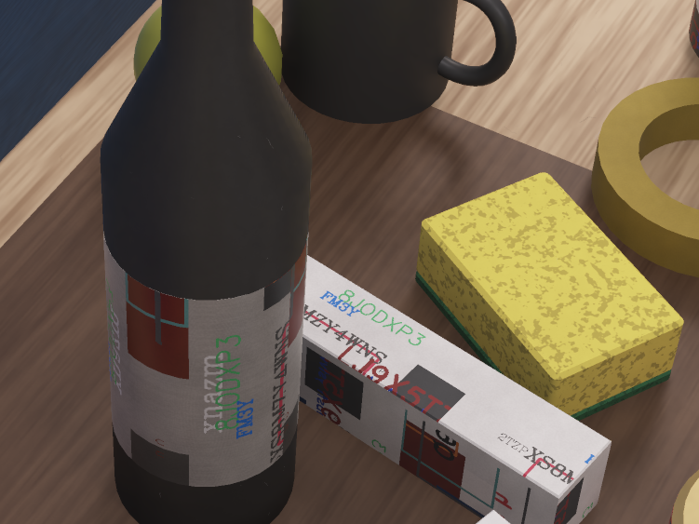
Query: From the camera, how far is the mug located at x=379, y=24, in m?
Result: The mug located at x=379, y=24 sits about 1.005 m away.
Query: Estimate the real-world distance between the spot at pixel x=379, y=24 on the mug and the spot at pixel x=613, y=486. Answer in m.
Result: About 0.251 m apart.
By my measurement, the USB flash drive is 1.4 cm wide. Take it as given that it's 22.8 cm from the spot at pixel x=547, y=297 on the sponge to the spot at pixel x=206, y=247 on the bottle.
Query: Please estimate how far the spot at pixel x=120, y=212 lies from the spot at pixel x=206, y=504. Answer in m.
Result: Straight line: 0.155 m.
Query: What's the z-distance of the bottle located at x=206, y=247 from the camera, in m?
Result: 0.743 m.
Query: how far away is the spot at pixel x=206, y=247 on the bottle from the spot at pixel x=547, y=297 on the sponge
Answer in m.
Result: 0.228 m
